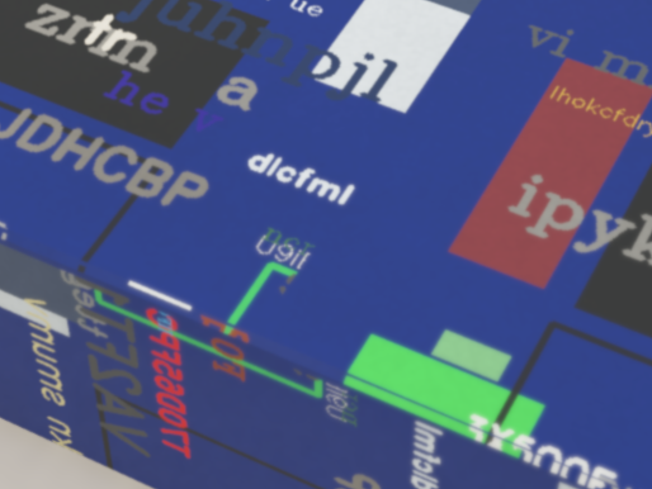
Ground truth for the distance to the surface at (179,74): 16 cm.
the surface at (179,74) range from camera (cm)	16
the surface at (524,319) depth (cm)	14.3
